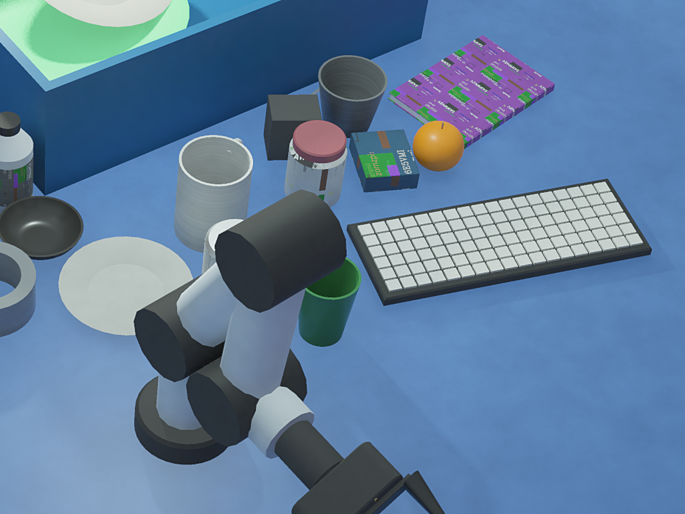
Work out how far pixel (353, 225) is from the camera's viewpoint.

Depth: 2.42 meters.

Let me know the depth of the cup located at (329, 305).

Around 2.23 meters.

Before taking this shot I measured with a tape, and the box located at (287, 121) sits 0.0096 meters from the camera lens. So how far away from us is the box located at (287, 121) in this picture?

That 0.0096 meters doesn't fit this picture. I'd estimate 2.46 meters.

